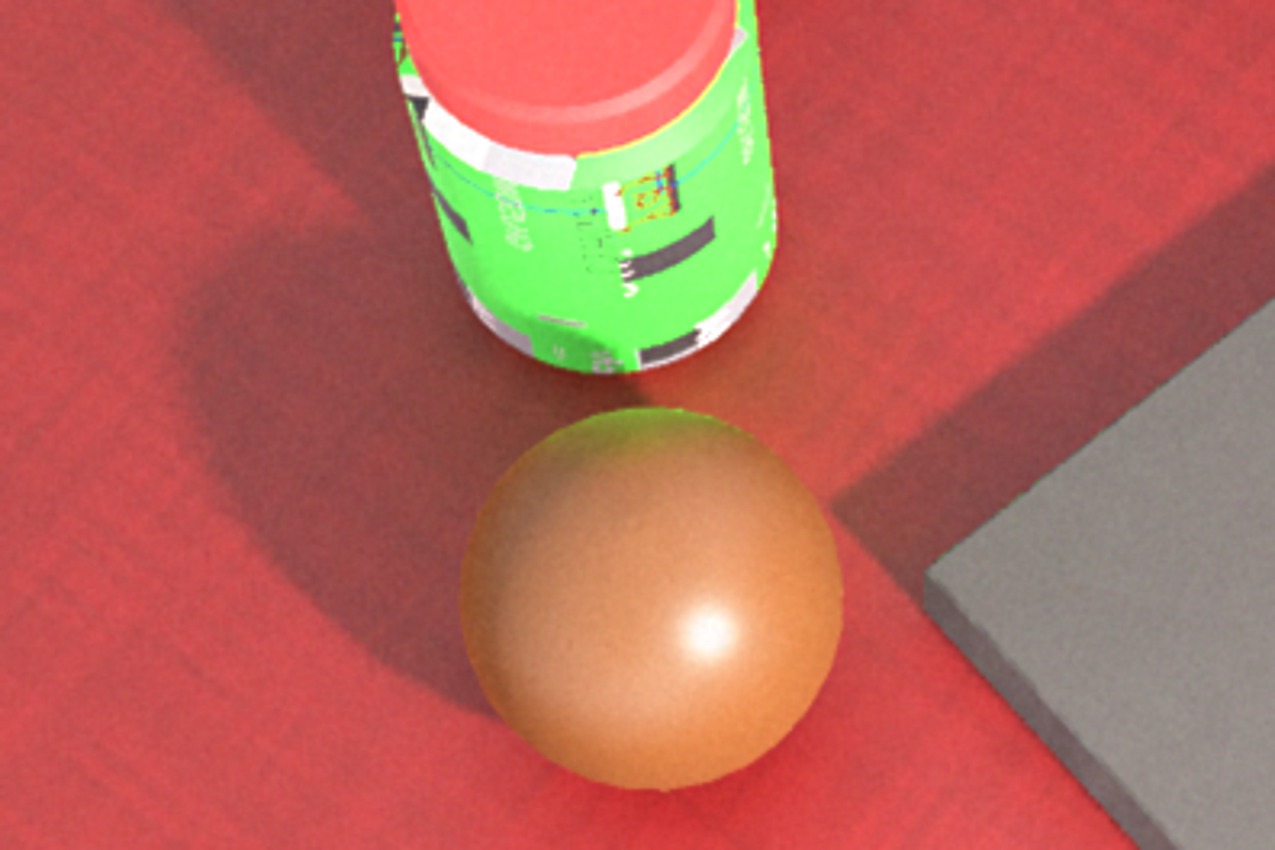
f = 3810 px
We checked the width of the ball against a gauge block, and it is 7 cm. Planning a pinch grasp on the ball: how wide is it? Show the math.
Physical size = 7.0 cm (as stated)
So the width is 7.0 cm.
